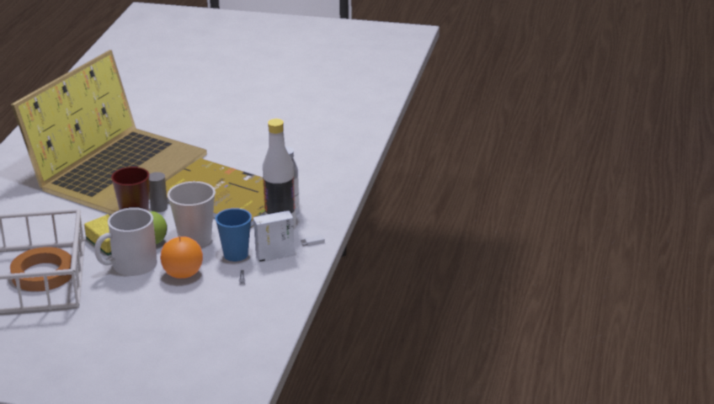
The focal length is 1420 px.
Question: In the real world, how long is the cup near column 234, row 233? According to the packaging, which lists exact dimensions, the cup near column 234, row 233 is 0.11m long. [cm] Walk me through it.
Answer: True size ≈ 11.0 cm (as stated)
There's nothing to calculate: the length is 11.0 cm.
